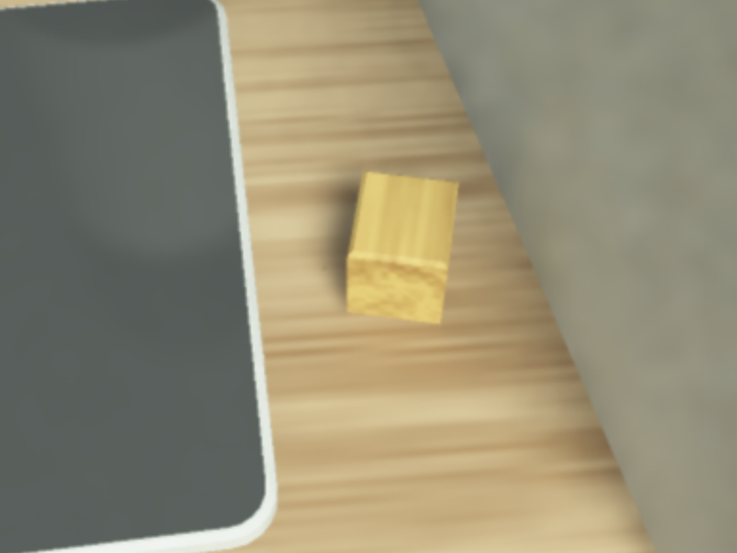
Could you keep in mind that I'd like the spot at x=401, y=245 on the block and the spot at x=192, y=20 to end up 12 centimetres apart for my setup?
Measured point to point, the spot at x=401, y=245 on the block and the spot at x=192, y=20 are 10.3 centimetres apart.
